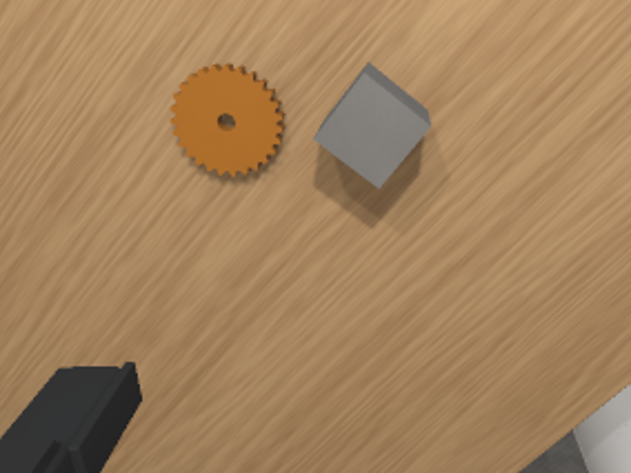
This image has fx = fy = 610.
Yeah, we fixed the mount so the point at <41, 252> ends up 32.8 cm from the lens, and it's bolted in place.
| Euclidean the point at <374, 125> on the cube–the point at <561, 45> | 9.3 cm |
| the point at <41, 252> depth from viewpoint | 32.8 cm |
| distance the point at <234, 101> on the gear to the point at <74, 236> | 11.2 cm |
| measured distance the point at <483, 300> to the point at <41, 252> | 22.5 cm |
